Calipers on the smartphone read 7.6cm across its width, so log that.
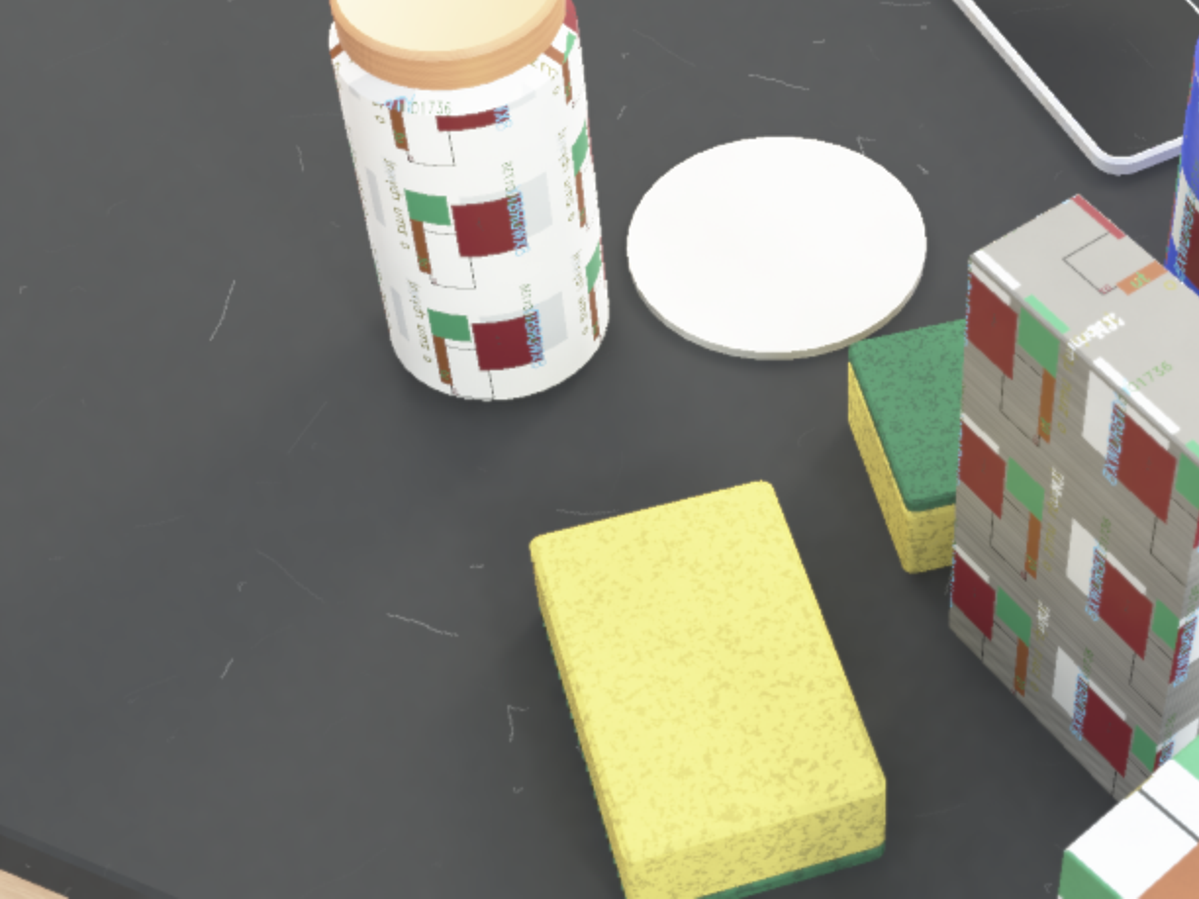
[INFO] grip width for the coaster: 10.2cm
